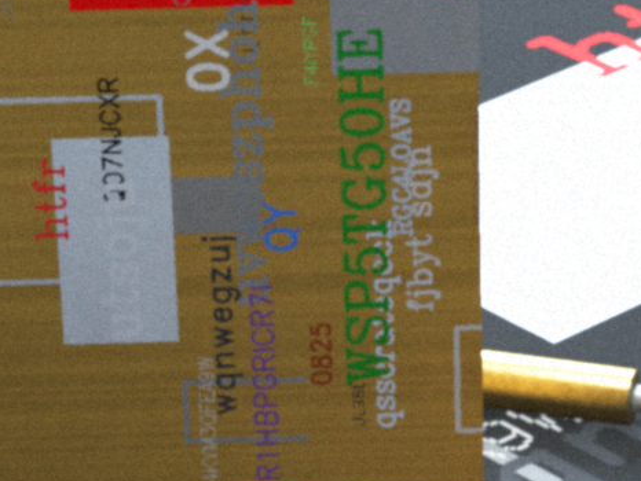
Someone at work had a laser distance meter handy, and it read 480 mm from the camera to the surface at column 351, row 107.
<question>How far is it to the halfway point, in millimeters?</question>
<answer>It works out to 240 mm.</answer>
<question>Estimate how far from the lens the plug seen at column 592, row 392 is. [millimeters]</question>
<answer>651 mm from the camera.</answer>
